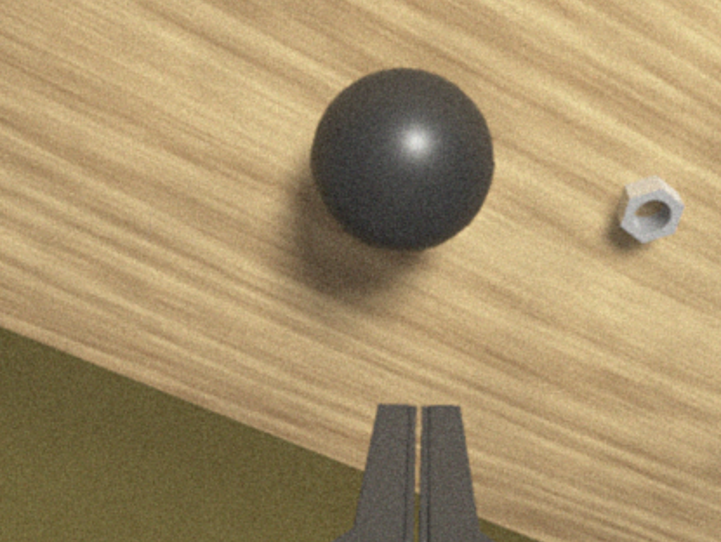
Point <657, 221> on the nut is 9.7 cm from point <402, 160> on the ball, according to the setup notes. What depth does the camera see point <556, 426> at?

Depth: 29.5 cm.

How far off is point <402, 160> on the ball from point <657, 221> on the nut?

Based on your figure, 9.7 cm.

